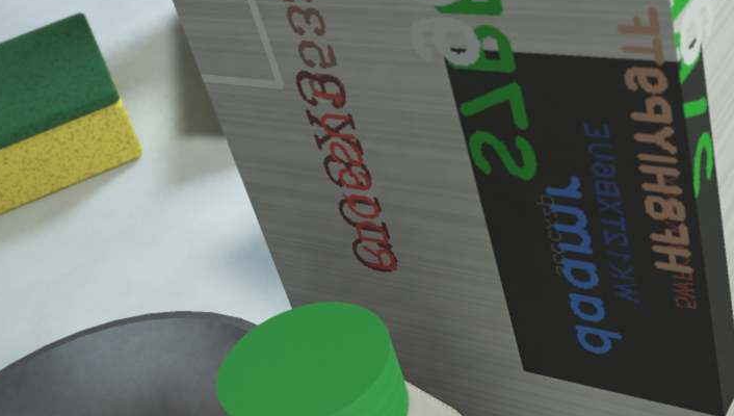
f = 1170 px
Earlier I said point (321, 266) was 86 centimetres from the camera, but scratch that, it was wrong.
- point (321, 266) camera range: 25 centimetres.
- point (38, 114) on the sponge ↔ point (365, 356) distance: 32 centimetres.
